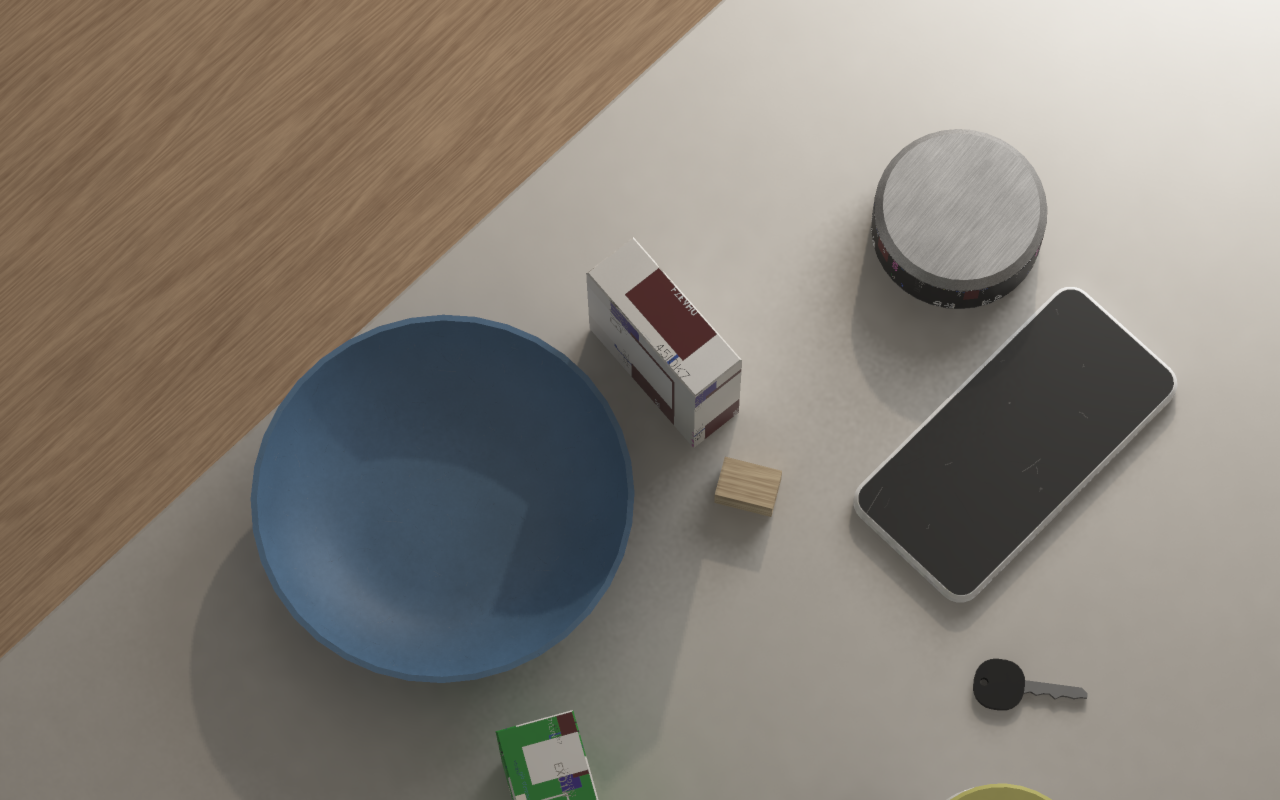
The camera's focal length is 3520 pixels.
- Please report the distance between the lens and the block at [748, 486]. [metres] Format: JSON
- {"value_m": 1.7}
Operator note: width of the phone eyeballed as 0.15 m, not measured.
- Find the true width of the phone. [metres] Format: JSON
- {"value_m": 0.08}
